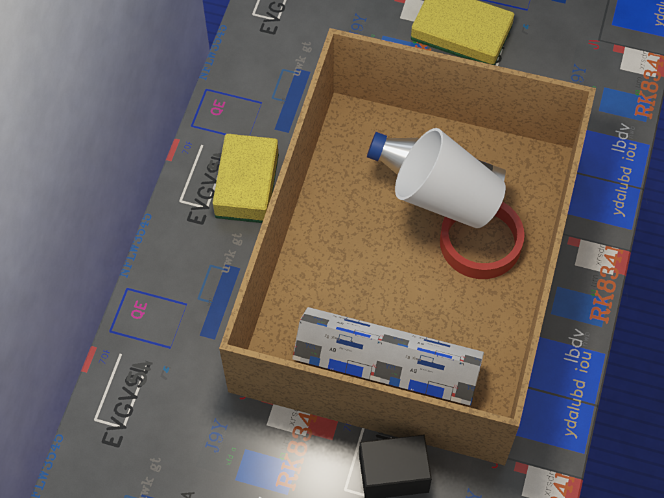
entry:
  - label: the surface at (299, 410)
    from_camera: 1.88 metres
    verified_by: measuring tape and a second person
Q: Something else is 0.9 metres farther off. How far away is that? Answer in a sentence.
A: That comes to 2.78 metres.
